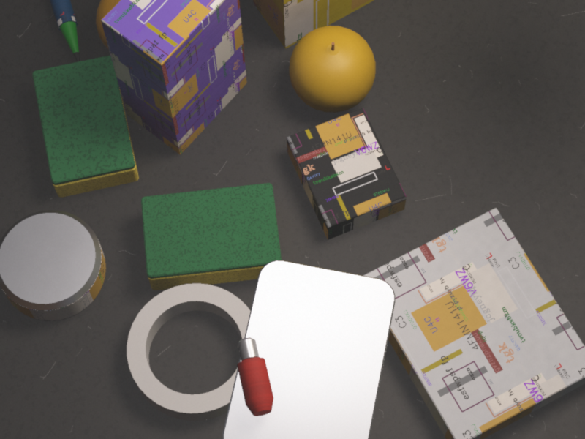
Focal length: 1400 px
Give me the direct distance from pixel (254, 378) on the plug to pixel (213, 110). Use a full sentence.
A straight line from pixel (254, 378) on the plug to pixel (213, 110) would be 42.1 cm long.

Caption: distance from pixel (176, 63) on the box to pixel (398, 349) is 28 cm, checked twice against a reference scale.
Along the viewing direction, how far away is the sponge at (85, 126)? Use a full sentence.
The z-distance from the camera to the sponge at (85, 126) is 115.1 cm.

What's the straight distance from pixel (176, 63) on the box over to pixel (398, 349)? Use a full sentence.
The distance from pixel (176, 63) on the box to pixel (398, 349) is 28 cm.

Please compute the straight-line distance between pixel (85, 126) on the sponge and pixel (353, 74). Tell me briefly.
Straight-line distance, pixel (85, 126) on the sponge to pixel (353, 74): 22.5 cm.

